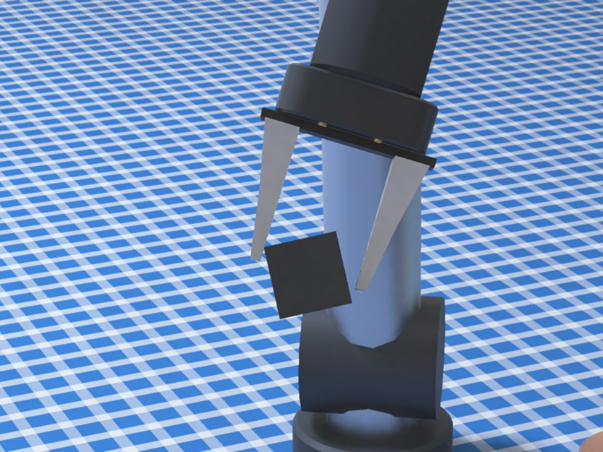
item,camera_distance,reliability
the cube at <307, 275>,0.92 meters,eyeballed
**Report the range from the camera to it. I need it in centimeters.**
116.5

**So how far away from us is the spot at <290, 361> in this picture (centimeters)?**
183

